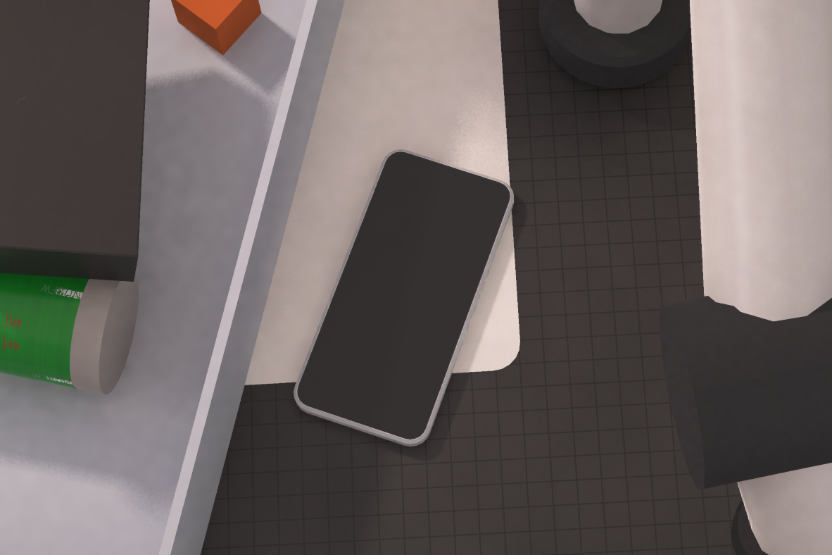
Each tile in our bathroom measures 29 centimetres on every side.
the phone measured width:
7 centimetres
